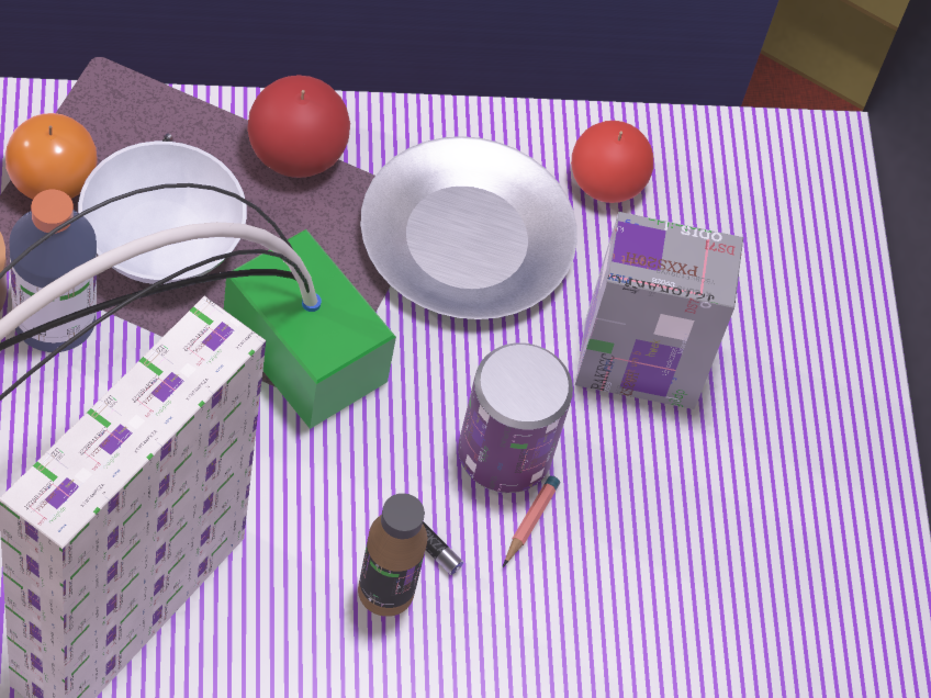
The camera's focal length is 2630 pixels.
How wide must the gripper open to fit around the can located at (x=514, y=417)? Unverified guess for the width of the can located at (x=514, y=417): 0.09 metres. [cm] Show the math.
Distance from the camera ≈ 195.7 cm
Edge pixels: (468, 406), (561, 429)
Apparent size = √((561 − 468)² + (429 − 406)²) = 96 px
Actual size = distance from the camera × apparent size / focal length = 195.7 × 96 / 2630 = 7.1 cm
